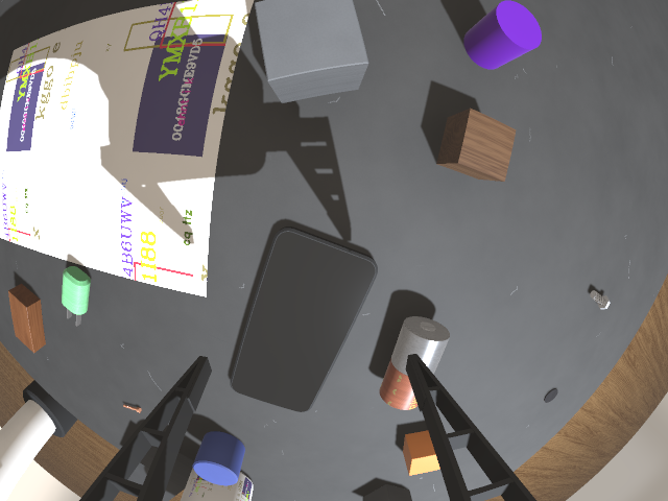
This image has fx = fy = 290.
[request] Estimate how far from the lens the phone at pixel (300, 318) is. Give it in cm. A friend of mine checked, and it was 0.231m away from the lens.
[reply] 23.1 centimeters
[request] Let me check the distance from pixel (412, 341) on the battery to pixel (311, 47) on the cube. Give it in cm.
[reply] 21.3 centimeters
